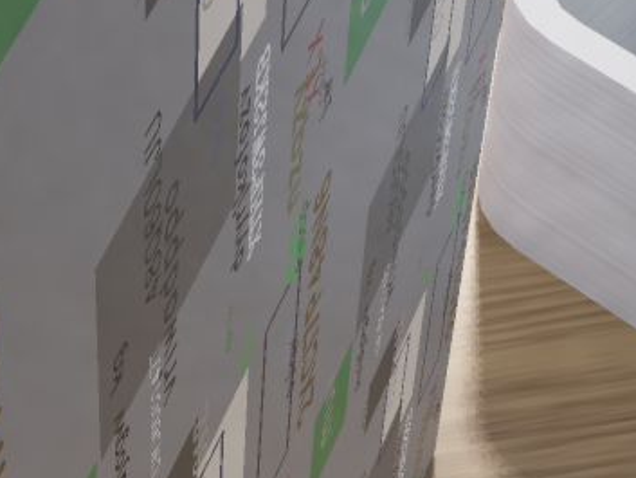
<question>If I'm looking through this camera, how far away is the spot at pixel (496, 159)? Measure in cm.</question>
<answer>The depth of the spot at pixel (496, 159) is 52.6 centimetres.</answer>
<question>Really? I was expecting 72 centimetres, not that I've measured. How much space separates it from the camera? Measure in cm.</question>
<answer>The spot at pixel (496, 159) has a depth from the camera of 52.6 centimetres.</answer>
